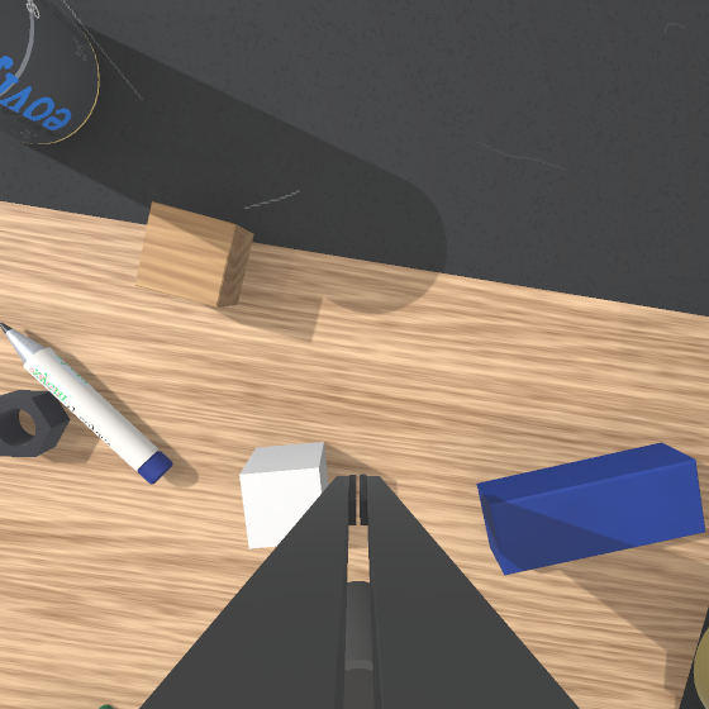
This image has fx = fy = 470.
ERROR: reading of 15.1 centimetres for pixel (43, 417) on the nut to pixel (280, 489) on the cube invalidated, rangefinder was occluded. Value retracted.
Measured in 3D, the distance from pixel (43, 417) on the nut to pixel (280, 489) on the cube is 10.5 centimetres.
